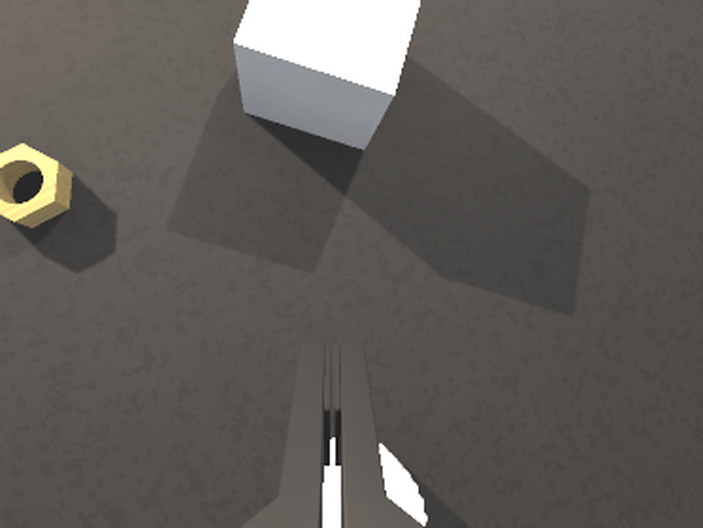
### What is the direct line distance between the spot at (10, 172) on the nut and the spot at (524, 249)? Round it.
approx. 0.21 m

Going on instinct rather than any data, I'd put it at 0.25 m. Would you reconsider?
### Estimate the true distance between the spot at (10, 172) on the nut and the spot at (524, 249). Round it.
approx. 0.21 m

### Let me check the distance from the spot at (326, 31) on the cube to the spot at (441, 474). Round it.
approx. 0.17 m

